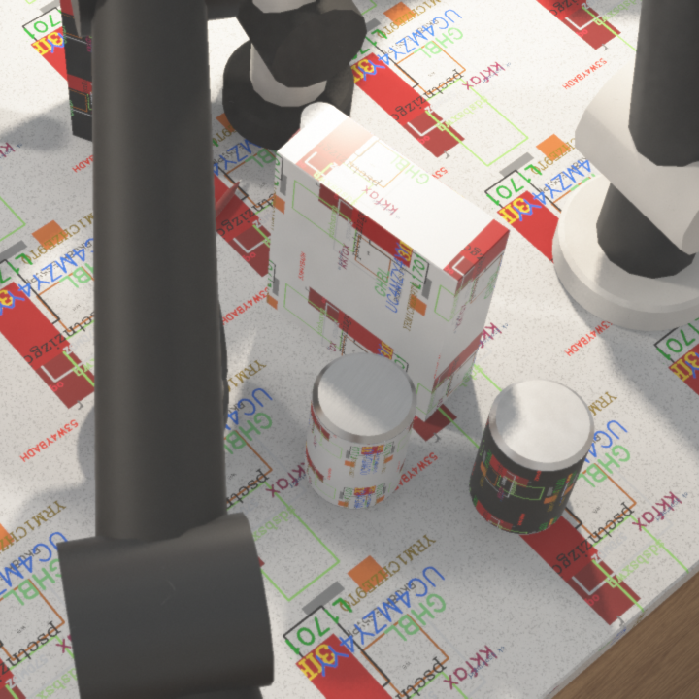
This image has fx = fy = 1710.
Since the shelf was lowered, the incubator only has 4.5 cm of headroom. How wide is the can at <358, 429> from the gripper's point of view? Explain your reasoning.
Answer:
Depth ≈ 119.8 cm
Edges: (309, 420), (408, 440)
Span in pixels = √((408 - 309)² + (440 - 420)²) = 101 px
Physical span = depth × span in pixels / focal length = 119.8 × 101 / 1710 = 7.1 cm
